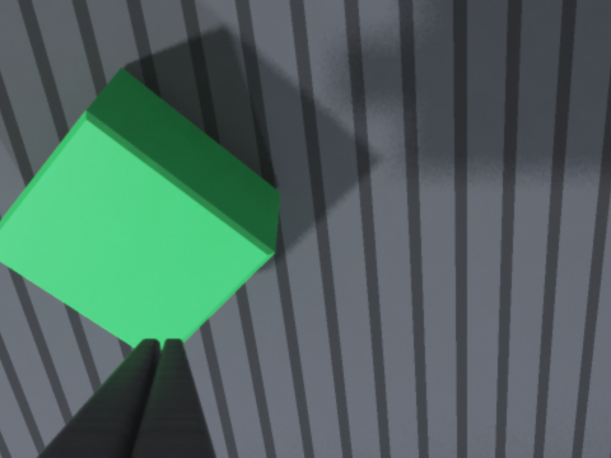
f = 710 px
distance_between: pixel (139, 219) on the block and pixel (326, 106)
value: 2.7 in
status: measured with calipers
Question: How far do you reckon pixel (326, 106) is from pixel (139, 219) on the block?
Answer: 2.7 in

